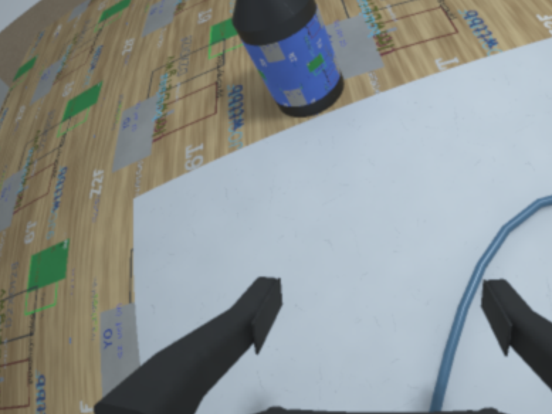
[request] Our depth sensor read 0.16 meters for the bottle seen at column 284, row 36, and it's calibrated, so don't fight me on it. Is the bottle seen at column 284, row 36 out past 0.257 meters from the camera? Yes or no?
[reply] no
